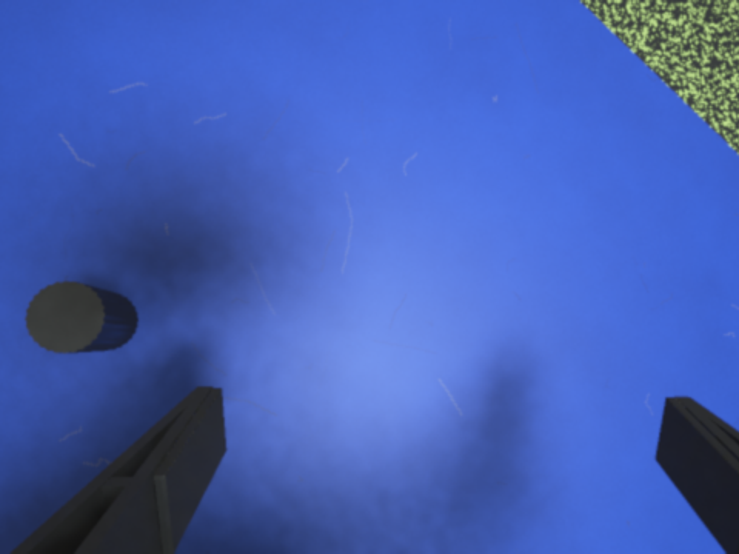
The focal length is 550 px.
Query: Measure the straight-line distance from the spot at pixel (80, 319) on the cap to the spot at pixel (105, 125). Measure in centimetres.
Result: roughly 6.6 cm
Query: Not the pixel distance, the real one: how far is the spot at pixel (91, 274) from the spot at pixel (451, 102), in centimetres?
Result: It's about 12.4 cm.
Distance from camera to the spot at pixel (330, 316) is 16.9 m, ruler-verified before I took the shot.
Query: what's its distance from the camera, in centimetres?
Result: That 16.9 m doesn't fit this picture. I'd estimate 16.9 cm.
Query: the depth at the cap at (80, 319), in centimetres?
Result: About 13.1 cm.
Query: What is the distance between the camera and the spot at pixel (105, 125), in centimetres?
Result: Estimated at 16.6 cm.
